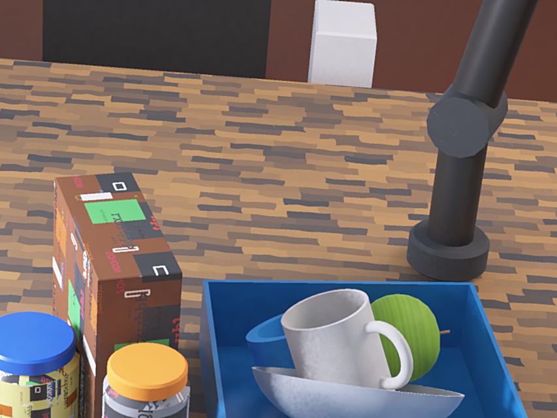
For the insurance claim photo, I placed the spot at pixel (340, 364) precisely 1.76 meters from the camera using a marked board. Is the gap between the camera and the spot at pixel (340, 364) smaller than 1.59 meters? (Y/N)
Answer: N
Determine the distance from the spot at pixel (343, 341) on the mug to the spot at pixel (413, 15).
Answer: 4.01 meters
